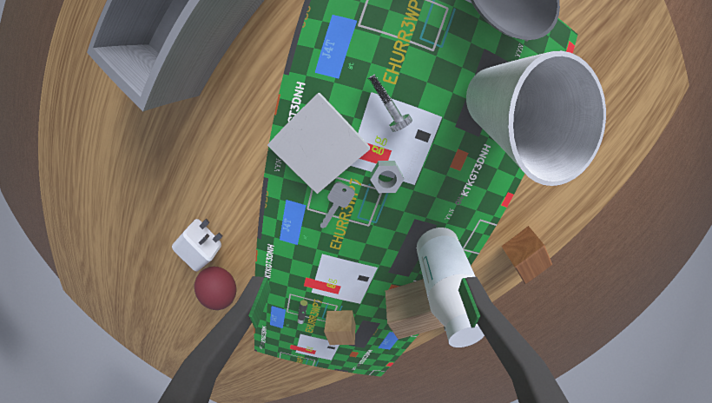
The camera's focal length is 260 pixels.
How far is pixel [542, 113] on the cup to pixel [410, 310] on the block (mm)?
234

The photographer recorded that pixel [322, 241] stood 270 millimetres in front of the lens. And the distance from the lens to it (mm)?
270

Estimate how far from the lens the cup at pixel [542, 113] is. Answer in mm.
164

